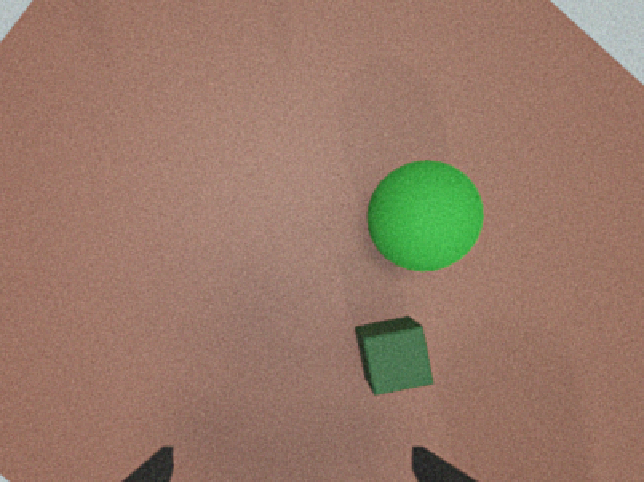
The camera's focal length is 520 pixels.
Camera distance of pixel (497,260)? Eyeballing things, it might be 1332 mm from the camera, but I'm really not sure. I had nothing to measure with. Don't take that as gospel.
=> 234 mm
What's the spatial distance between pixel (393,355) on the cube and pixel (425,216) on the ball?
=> 57 mm
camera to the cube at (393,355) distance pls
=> 207 mm
